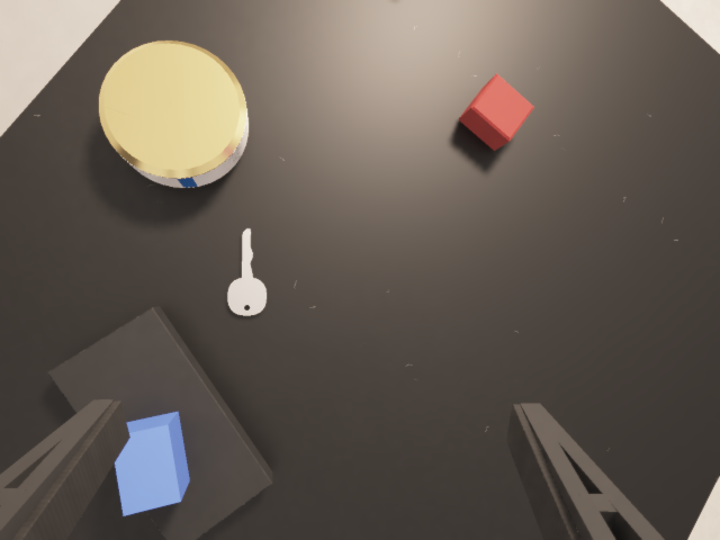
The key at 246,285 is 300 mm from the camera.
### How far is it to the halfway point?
150 mm.

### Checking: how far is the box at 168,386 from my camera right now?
~272 mm.

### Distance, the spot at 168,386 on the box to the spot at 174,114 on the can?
~158 mm.

